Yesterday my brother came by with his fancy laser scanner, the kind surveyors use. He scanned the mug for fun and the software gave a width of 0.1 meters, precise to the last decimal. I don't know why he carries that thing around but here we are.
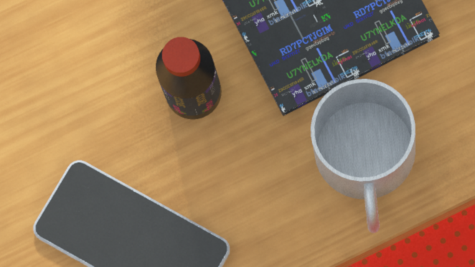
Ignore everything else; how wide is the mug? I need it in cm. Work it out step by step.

Actual size = 10.0 cm (as stated)
So the width is 10.0 cm.
